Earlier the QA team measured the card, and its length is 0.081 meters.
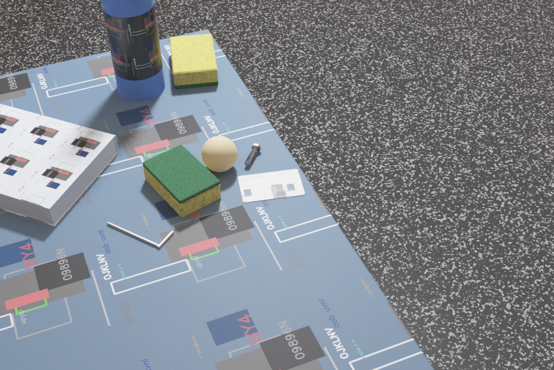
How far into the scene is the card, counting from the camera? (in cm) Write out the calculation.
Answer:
Real size = 8.1 cm (from the question)
Edge pixels: (240, 189), (301, 181)
Apparent size = sqrt((301 - 240)^2 + (189 - 181)^2) = 62 px
Focal length ≈ 770 px
Distance from the camera = focal length * real size / apparent size = 770 * 8.1 / 62 = 100.6 cm
